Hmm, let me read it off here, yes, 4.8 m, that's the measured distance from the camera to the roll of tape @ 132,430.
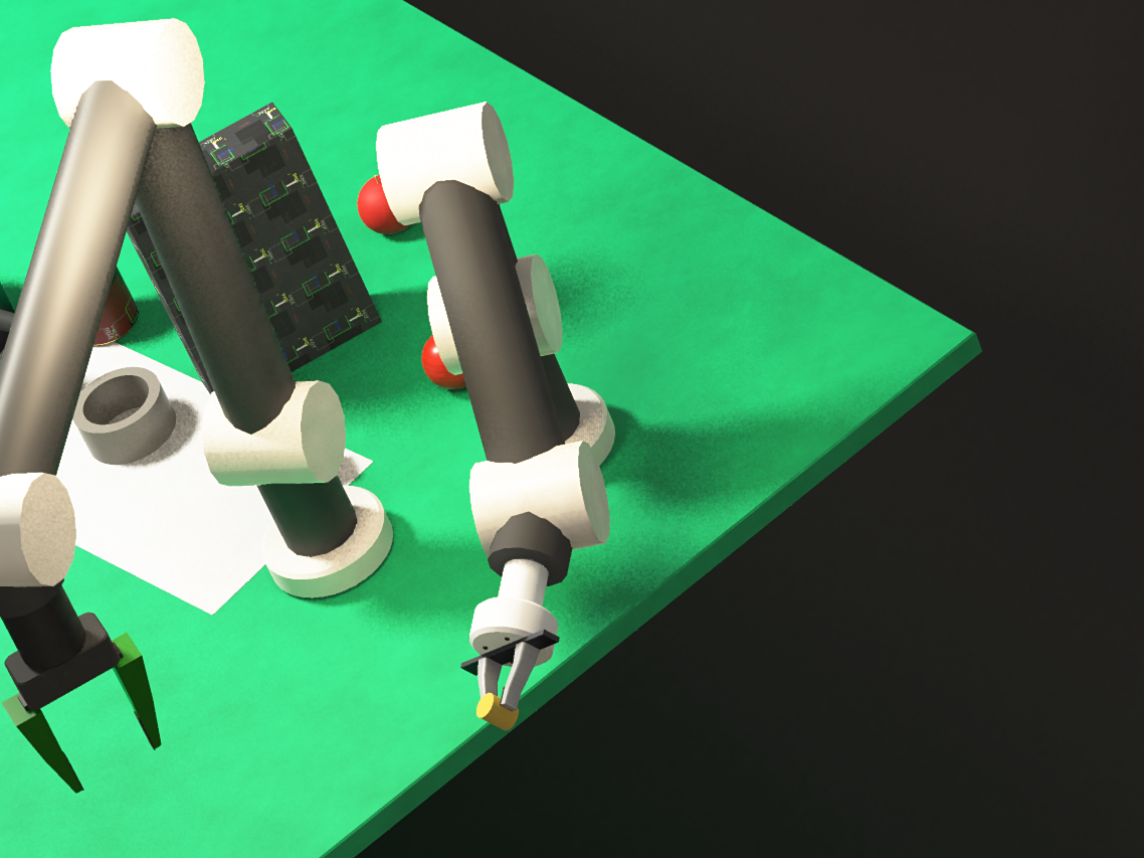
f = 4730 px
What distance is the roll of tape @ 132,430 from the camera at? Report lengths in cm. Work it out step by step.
Depth ≈ 480.0 cm (from the question)
No estimate is needed, so the answer is 480.0 cm.
